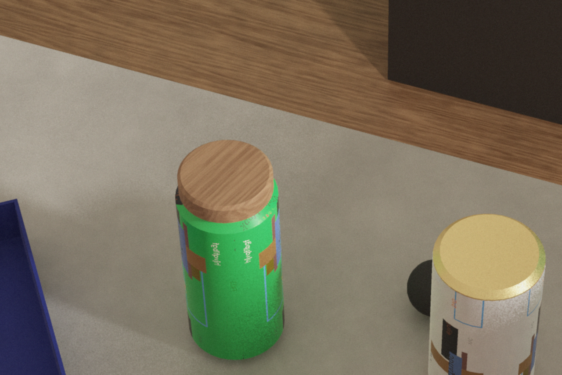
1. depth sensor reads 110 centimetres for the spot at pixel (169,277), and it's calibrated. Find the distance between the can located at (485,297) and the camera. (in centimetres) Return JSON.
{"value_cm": 95.4}
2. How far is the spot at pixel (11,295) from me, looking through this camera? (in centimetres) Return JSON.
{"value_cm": 108.8}
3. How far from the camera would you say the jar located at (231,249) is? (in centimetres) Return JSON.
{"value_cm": 98.5}
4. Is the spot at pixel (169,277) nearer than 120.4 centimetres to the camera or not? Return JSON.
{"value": true}
